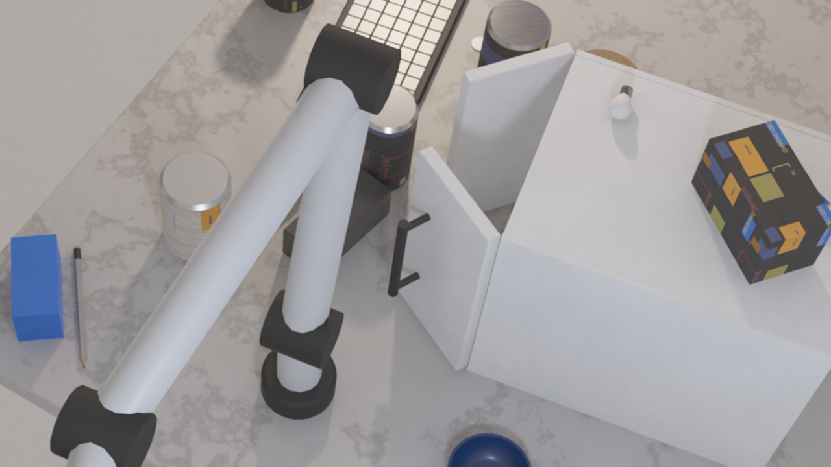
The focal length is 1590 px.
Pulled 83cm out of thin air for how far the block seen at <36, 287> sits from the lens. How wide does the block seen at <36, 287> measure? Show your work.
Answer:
Depth ~ 161.8 cm
Edge pixels: (12, 288), (62, 286)
Span in the image = sqrt((62 - 12)**2 + (288 - 286)**2) = 50 px
Actual span = depth * span in the image / focal length = 161.8 * 50 / 1590 = 5.1 cm
